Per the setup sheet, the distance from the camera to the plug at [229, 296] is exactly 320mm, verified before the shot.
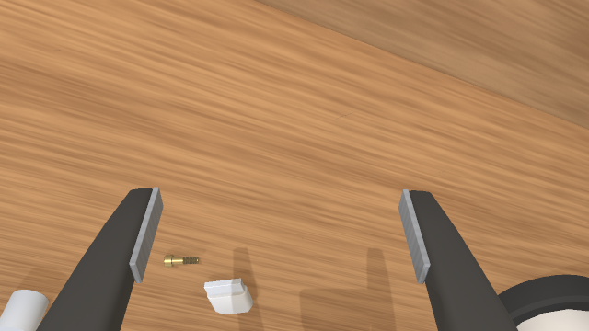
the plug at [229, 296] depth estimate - 320mm.
